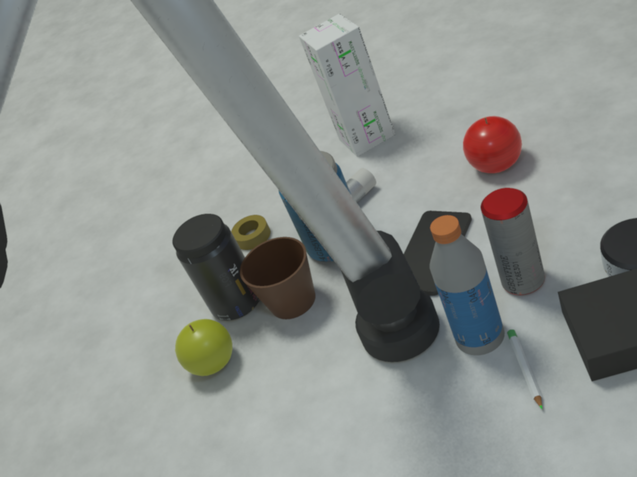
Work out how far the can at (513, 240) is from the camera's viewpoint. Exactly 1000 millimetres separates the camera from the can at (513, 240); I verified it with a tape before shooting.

1000 millimetres.

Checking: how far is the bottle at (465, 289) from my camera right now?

948 millimetres from the camera.

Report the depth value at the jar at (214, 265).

1129 millimetres.

